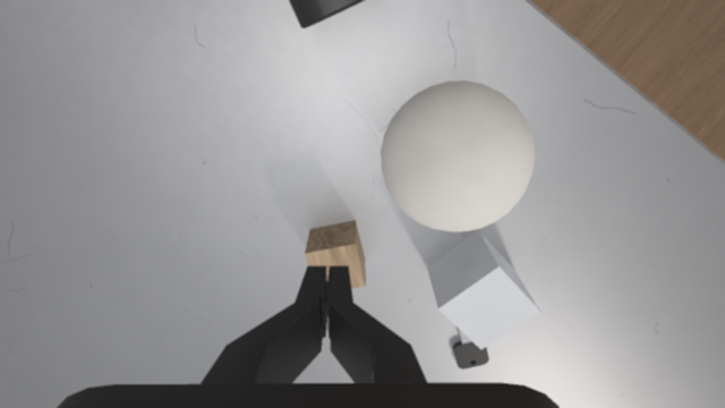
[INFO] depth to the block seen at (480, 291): 21 centimetres
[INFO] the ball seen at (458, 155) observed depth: 15 centimetres
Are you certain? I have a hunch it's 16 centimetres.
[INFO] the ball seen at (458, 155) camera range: 15 centimetres
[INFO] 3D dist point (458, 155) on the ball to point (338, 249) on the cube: 9 centimetres
